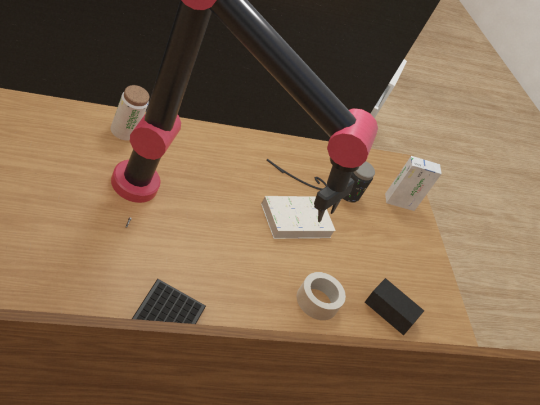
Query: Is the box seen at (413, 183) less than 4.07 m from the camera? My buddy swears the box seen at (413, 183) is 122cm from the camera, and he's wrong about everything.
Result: yes
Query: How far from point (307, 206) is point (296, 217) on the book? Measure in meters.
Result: ~0.06 m
